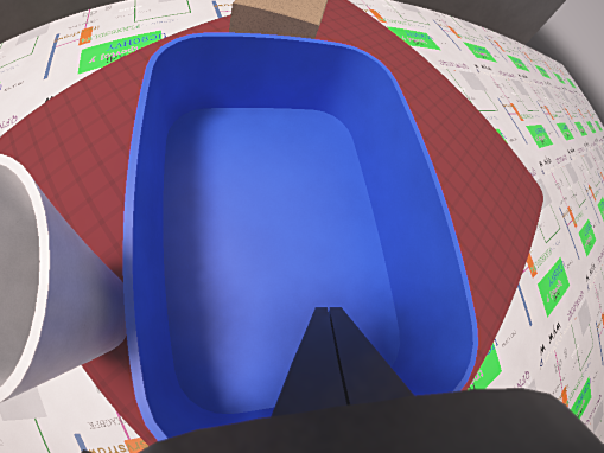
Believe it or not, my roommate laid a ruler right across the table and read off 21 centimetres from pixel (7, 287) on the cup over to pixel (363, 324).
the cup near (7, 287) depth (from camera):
9 centimetres
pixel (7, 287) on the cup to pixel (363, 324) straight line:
21 centimetres
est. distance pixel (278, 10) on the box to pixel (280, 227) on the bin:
16 centimetres
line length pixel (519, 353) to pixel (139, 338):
31.2 centimetres
